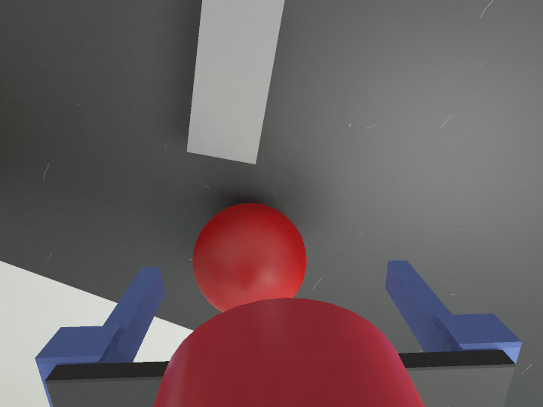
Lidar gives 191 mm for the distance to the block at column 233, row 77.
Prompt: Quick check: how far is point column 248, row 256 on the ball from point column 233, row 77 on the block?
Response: Approx. 104 mm.

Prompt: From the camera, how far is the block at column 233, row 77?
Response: 191 mm.

